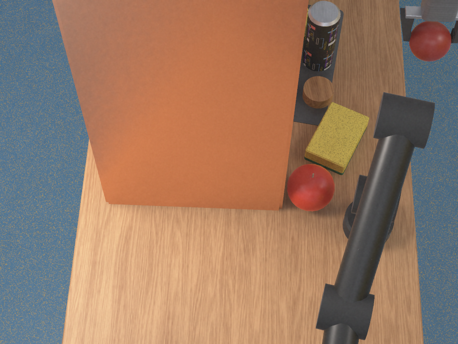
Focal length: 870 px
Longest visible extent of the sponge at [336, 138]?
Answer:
About 0.11 m.
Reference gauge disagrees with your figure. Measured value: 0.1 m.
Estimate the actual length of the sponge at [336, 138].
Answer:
0.1 m.
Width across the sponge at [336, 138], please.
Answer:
About 0.06 m.
